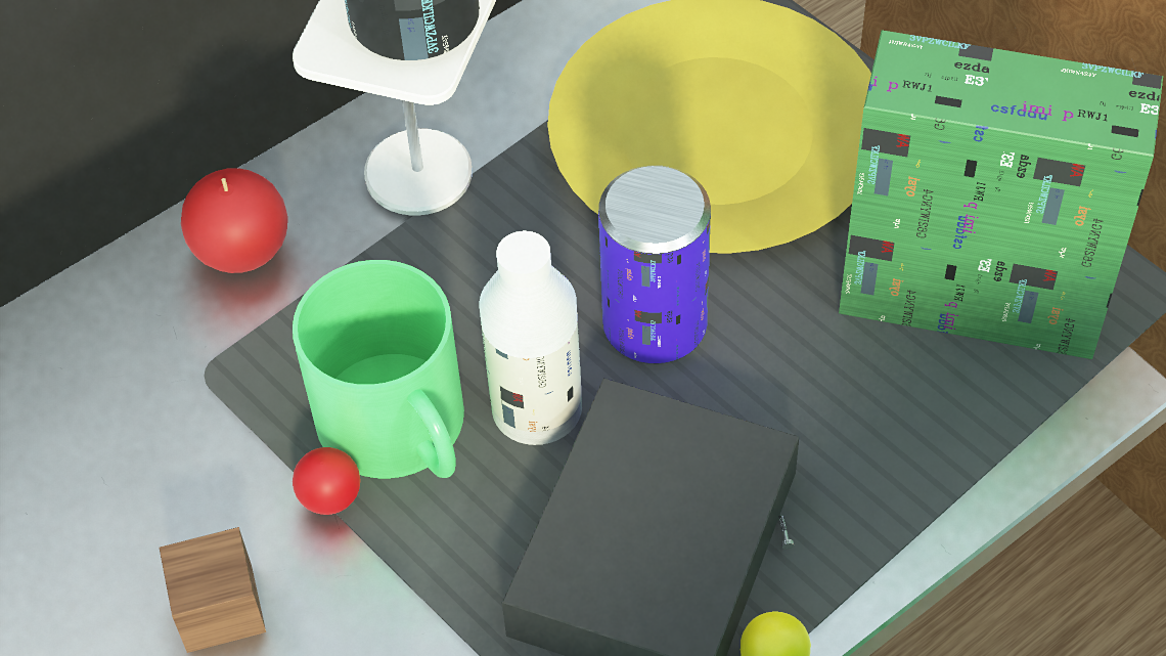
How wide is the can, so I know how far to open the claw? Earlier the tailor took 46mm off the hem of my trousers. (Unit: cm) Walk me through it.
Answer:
Distance: about 124.8 cm
Endpoints: (600, 264), (708, 264)
Span in pixels = 708 - 600 = 108 px
Focal length: about 2100 px
Physical span = distance * span in pixels / focal length = 124.8 * 108 / 2100 = 6.4 cm
